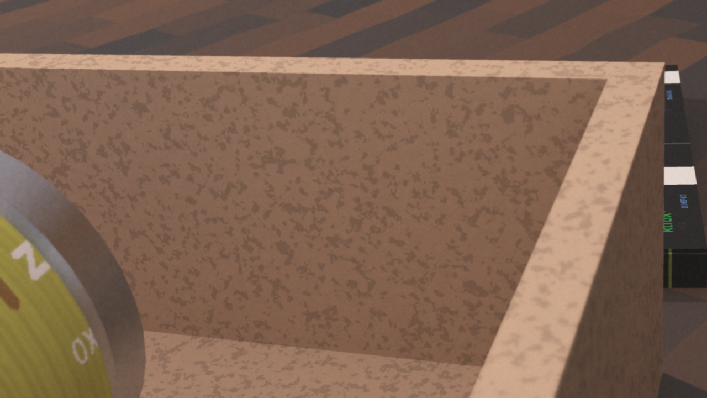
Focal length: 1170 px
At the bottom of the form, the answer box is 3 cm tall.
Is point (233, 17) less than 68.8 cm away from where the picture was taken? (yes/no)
yes
